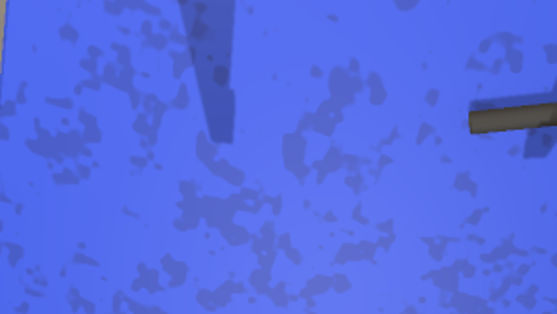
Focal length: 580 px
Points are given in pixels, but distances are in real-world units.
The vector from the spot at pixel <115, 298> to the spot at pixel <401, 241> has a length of 9.6cm.
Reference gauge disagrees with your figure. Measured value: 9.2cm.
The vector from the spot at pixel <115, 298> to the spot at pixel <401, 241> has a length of 9.2cm.
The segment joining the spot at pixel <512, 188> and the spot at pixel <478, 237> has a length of 1.7cm.
